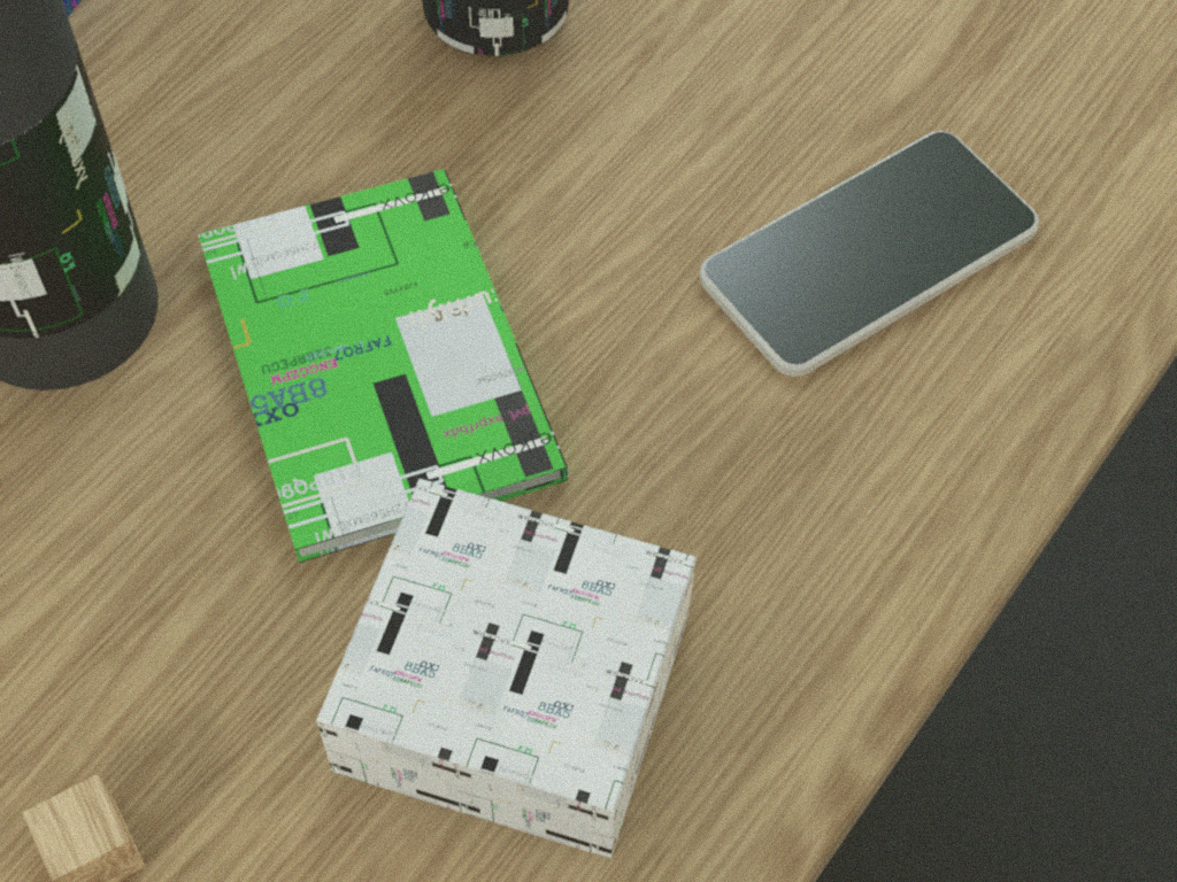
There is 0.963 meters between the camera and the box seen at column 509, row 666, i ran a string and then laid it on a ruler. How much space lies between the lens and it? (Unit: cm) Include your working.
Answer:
Distance ≈ 96.3 cm (given)
No estimate is needed, so the answer is 96.3 cm.
